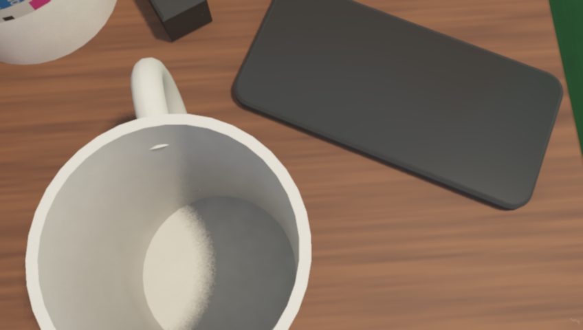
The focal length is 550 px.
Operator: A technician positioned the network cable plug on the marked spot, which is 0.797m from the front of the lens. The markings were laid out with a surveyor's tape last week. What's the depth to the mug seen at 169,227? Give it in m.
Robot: 0.245
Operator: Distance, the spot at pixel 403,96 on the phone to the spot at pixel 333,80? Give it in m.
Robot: 0.034
